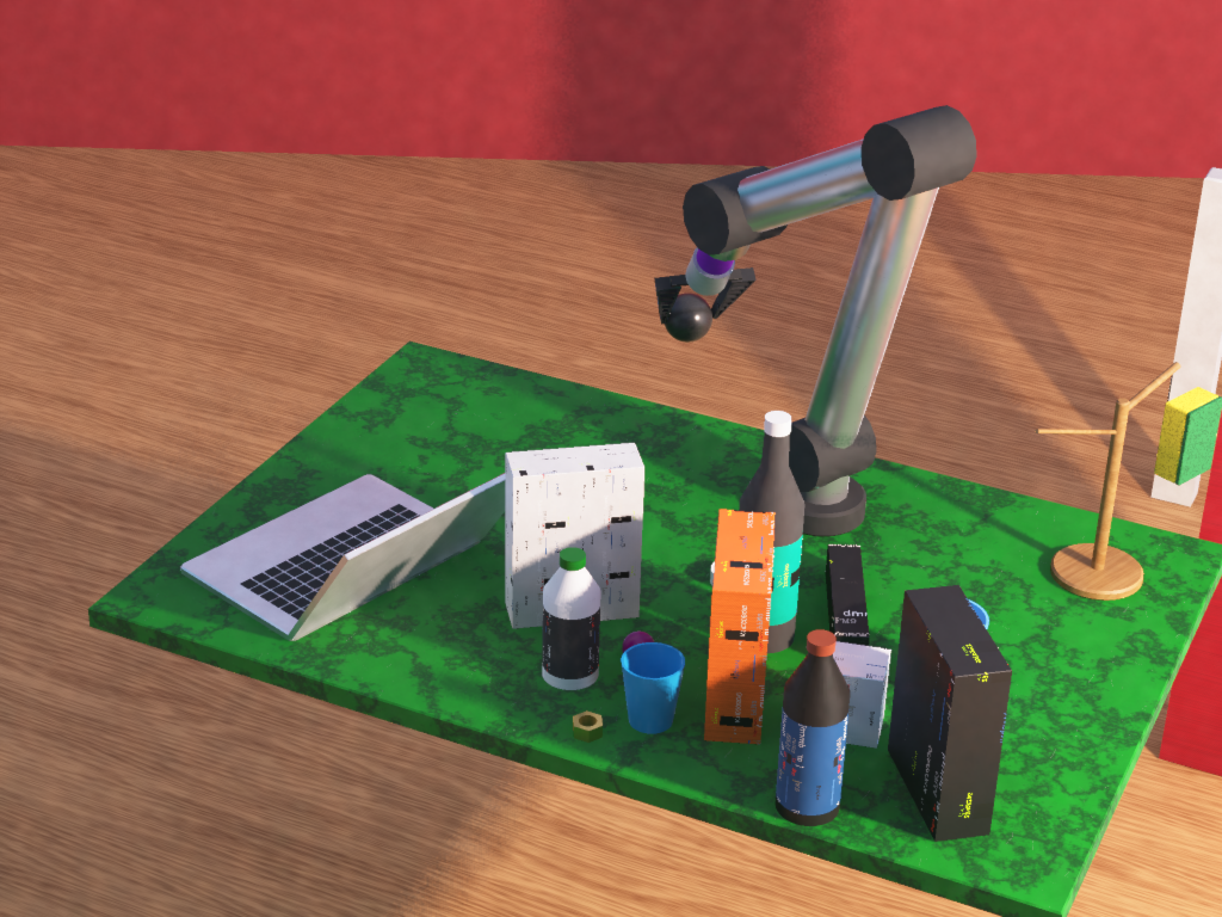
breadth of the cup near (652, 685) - 0.06m
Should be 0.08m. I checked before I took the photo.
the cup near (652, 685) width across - 0.08m
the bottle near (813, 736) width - 0.09m
